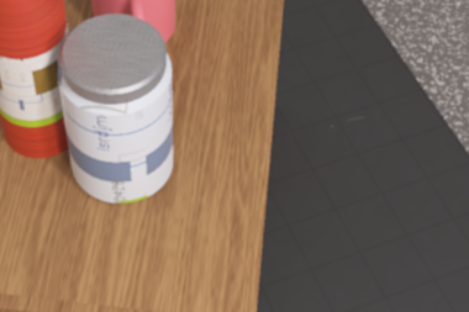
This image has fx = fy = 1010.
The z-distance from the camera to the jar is 65.3 cm.
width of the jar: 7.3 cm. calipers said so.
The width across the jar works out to 7.3 cm.
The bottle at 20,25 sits 65.8 cm from the camera.
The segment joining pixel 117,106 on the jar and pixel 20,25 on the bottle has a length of 8.3 cm.
